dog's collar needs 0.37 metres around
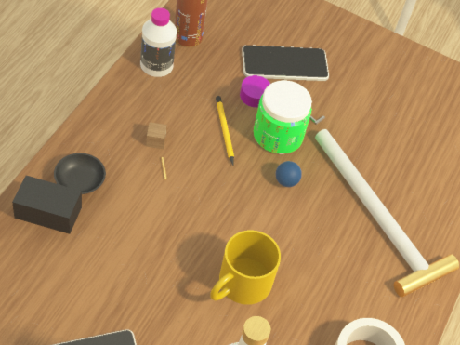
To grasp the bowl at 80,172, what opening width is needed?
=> Probably around 0.08 metres.
